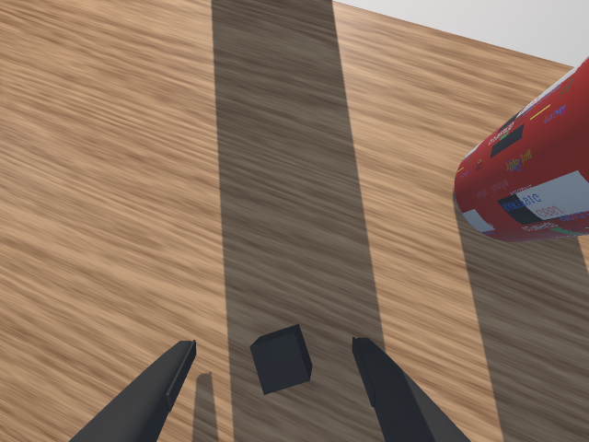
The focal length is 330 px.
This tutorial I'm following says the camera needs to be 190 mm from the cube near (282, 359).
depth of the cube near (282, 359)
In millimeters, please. 148 mm
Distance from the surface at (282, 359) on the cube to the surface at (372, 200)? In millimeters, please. 91 mm
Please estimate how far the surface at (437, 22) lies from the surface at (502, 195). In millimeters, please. 1176 mm
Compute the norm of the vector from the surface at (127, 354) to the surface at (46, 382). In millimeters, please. 50 mm
